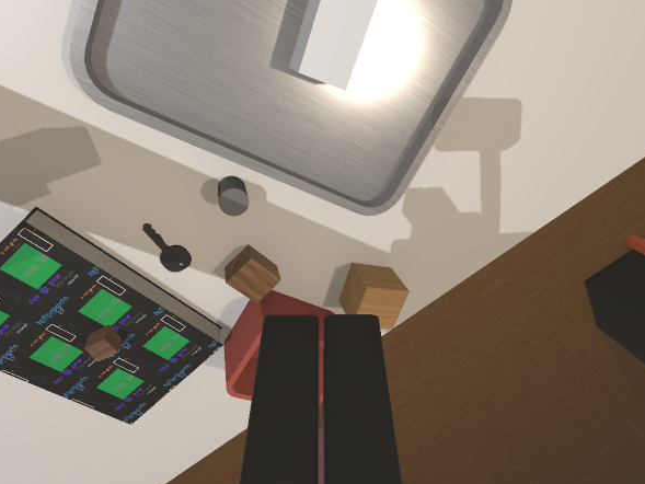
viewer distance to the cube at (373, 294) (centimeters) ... 35.4
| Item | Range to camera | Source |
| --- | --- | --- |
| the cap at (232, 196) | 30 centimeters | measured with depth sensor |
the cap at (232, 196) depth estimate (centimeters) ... 30
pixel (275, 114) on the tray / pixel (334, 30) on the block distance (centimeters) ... 7.8
